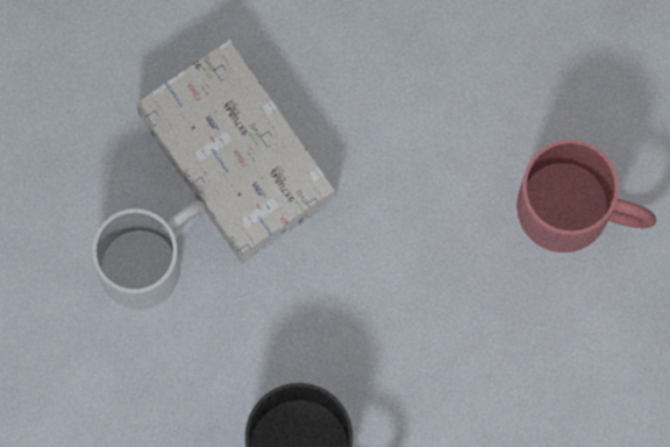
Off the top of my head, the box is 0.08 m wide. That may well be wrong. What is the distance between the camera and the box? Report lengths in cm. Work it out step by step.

Real size ≈ 9.6 cm
Edges: (187, 184), (284, 117)
Size in the image = √((284 - 187)² + (184 - 117)²) = 118 px
Focal length ≈ 4410 px
Distance from the camera = focal length · real size / size in the image = 4410 · 9.6 / 118 = 358.8 cm
